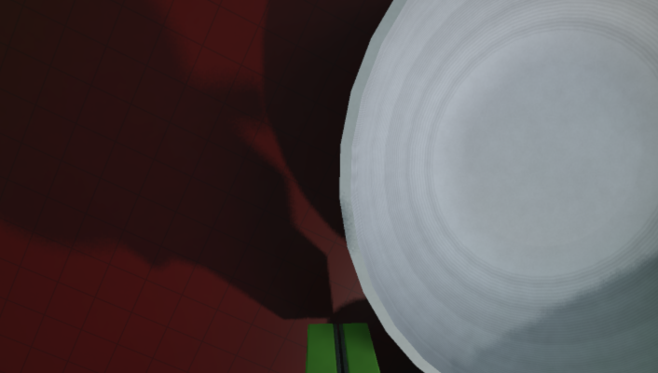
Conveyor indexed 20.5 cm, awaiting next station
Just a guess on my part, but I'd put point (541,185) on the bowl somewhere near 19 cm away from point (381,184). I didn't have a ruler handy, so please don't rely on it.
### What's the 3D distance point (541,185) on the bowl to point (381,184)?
6.3 cm

